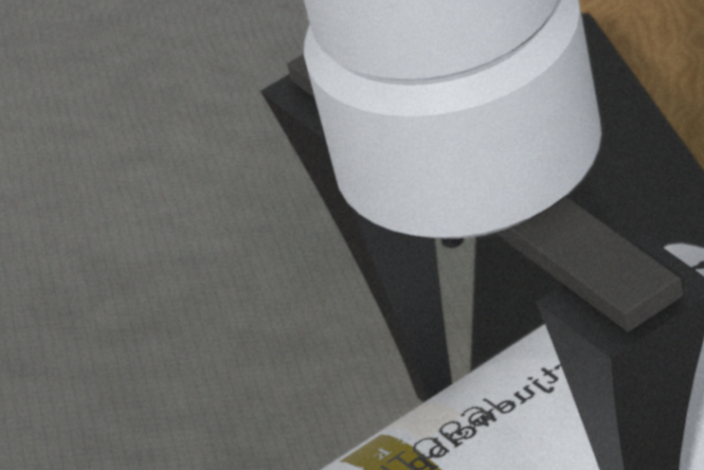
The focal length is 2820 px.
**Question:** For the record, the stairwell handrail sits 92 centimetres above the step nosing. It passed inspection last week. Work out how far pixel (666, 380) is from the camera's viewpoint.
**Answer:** Roughly 60.5 centimetres

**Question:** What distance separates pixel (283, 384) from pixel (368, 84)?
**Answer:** Roughly 255.4 centimetres

